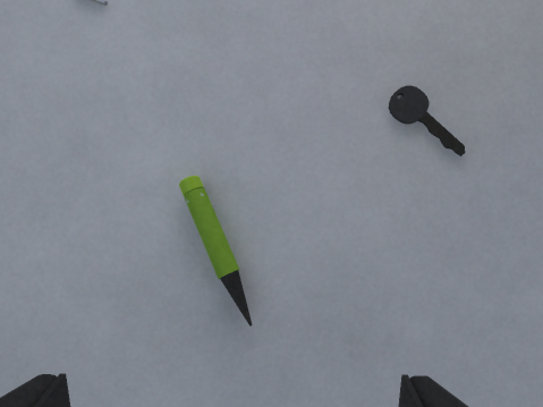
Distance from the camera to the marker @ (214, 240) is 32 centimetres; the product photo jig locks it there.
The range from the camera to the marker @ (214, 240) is 32 centimetres.
